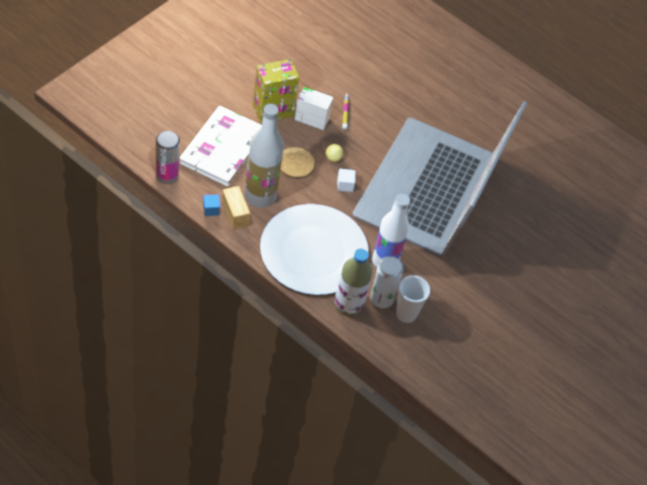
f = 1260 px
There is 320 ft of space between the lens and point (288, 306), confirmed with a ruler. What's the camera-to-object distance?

320 ft can't be right. It looks like about 12.3 ft.

